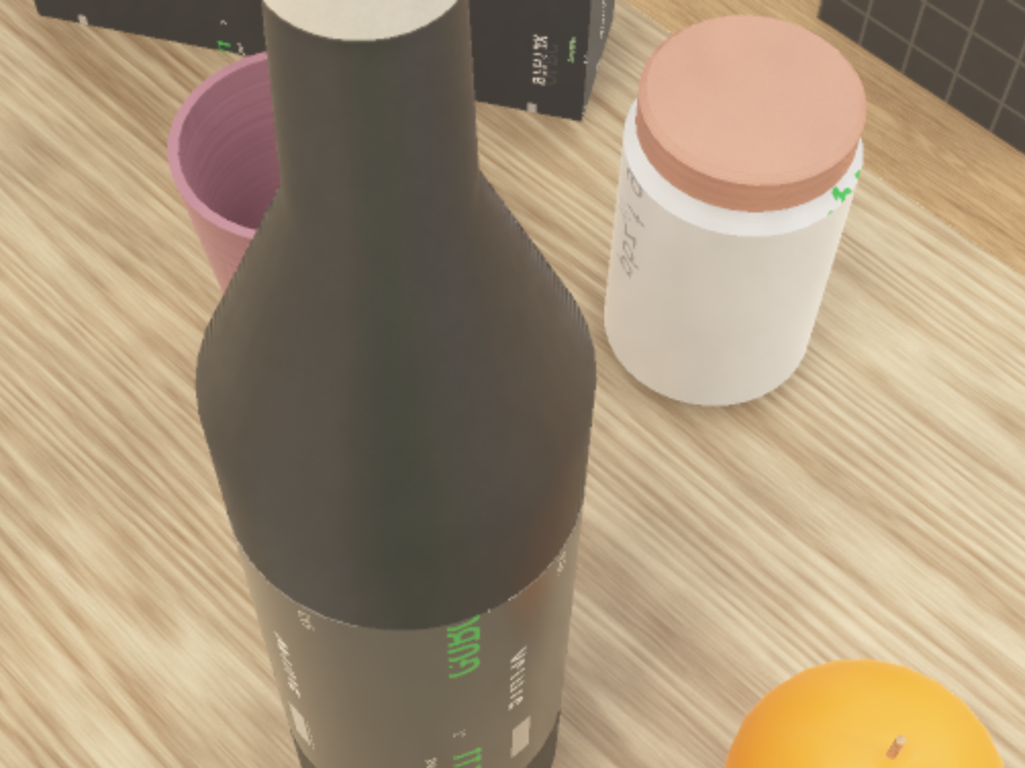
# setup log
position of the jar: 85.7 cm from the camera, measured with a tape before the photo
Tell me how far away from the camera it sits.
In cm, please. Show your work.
Distance = 85.7 cm (your figure)
No estimate is needed, so the answer is 85.7 cm.
